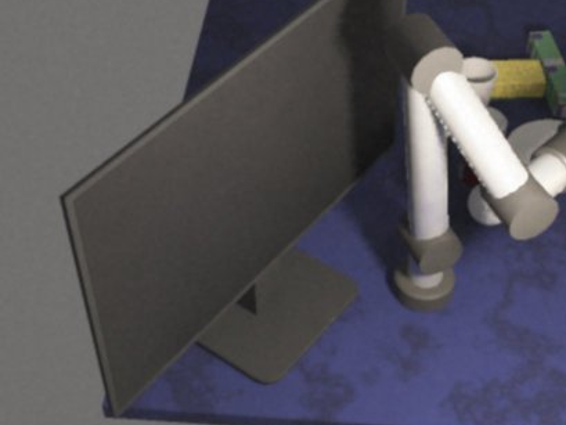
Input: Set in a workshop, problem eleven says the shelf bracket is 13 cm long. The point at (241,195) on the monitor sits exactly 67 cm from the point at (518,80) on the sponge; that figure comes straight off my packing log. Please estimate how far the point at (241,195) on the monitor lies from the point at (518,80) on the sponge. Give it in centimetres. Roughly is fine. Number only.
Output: 67
